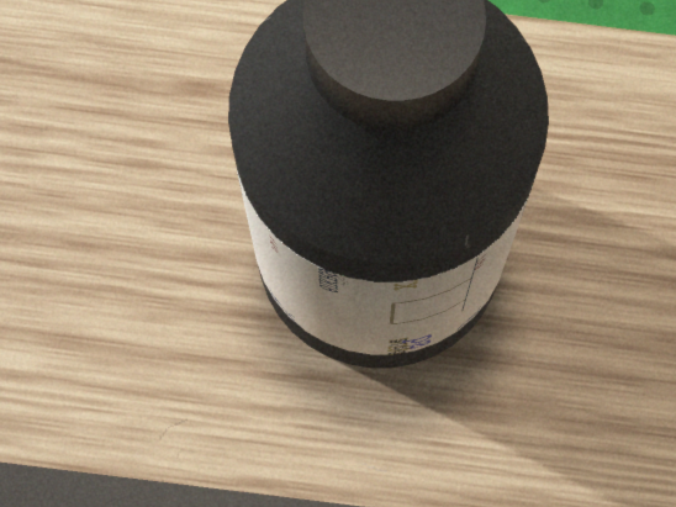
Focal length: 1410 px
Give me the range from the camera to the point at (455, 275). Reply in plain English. I'd estimate 27.7 centimeters.
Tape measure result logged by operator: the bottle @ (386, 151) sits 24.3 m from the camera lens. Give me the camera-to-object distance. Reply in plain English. That 24.3 m doesn't fit this picture. I'd estimate 24.3 centimeters.
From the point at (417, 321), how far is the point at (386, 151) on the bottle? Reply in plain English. It's about 6.8 centimeters.
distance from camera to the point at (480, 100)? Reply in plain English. Close to 24.6 centimeters.
